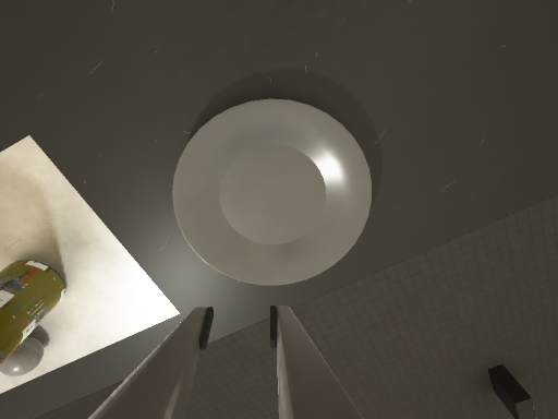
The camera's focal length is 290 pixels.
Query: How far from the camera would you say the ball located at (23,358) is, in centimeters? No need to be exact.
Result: 34 cm.
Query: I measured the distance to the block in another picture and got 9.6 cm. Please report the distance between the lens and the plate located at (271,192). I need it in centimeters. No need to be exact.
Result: 30 cm.
